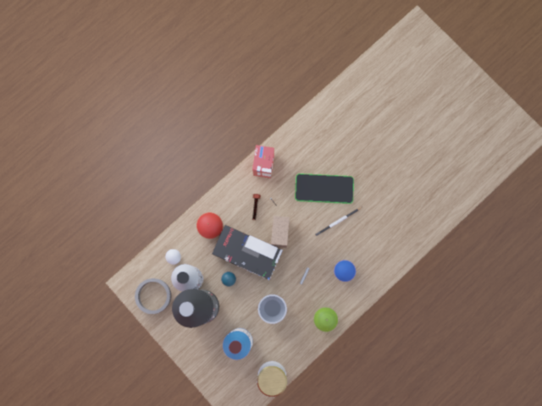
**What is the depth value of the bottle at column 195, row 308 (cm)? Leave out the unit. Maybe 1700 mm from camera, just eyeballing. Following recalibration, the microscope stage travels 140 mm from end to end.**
135

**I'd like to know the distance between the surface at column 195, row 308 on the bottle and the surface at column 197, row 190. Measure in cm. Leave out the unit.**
109

